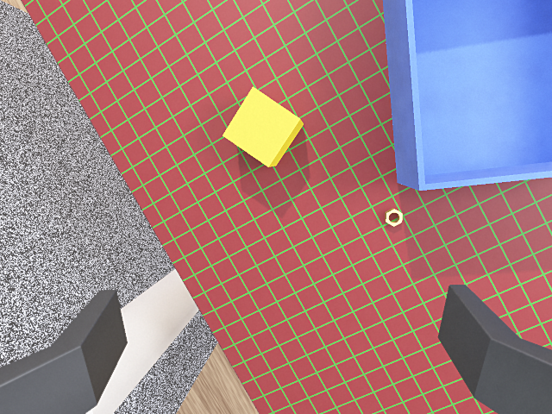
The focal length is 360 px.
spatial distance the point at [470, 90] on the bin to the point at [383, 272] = 16 cm
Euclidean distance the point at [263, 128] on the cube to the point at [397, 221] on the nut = 14 cm
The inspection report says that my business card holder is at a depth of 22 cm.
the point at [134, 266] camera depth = 81 cm
